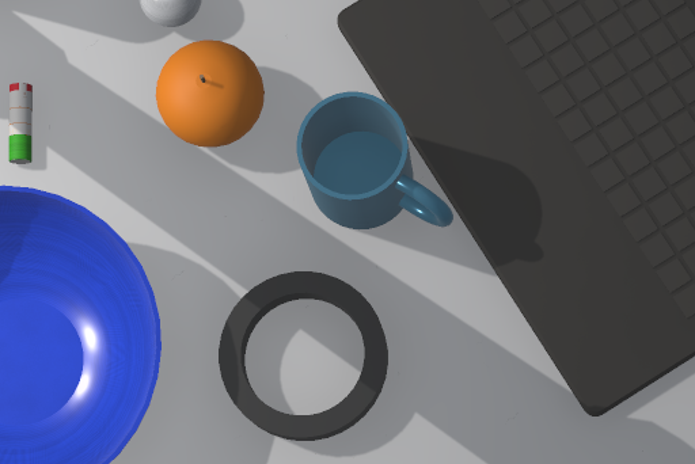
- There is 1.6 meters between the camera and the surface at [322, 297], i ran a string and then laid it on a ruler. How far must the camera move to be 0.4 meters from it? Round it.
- 1.2 meters.
